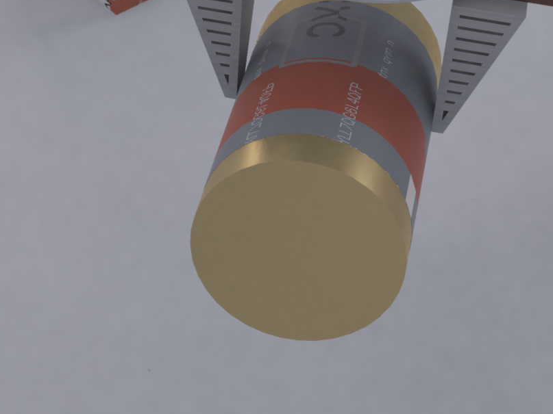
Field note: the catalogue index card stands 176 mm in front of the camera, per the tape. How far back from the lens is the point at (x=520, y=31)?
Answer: 1010 mm
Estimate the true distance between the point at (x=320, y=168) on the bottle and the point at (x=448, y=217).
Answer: 378 mm
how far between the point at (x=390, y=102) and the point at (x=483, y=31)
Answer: 36 mm
